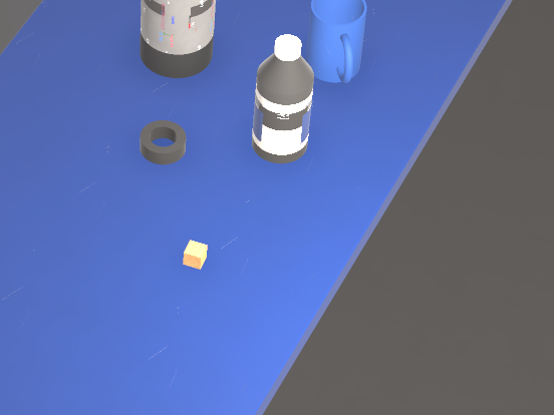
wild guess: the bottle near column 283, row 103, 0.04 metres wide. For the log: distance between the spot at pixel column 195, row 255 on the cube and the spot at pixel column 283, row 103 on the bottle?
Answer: Roughly 0.21 metres.
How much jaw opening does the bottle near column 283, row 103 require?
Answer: I'd estimate 0.07 metres.
